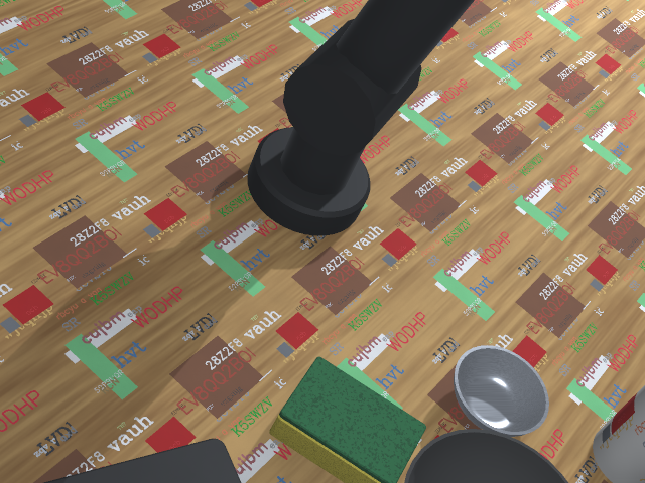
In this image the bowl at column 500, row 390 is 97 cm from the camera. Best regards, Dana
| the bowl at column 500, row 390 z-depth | 97 cm |
